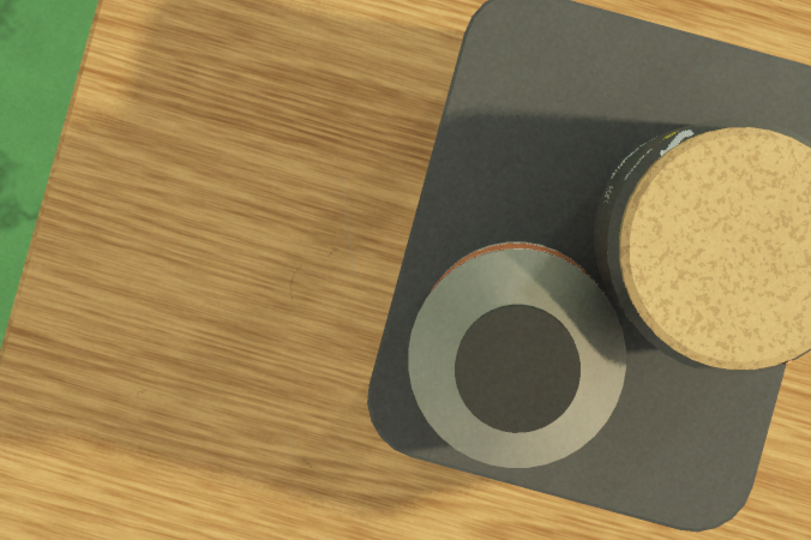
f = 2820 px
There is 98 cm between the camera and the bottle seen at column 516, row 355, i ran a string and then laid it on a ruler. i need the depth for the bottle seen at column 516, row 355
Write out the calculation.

Depth ≈ 98.0 cm, as given
No estimate is needed, so the answer is 98.0 cm.
